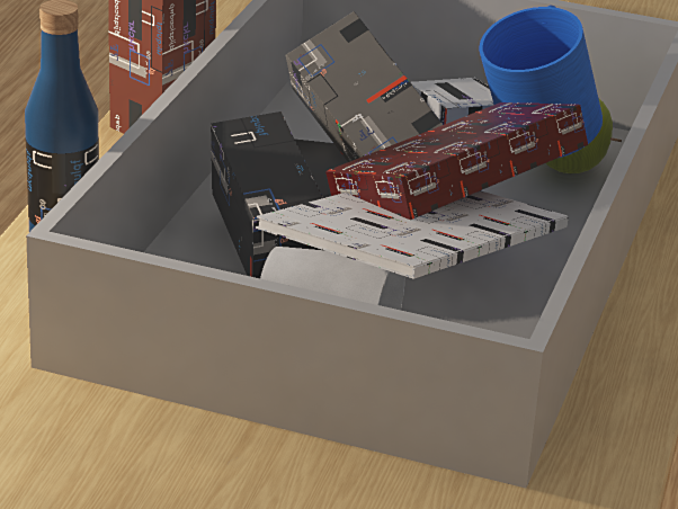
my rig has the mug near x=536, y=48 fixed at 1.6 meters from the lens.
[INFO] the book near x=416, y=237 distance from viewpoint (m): 1.34
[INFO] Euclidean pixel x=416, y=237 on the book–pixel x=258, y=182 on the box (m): 0.17
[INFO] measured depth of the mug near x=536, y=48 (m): 1.6
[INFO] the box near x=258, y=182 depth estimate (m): 1.46
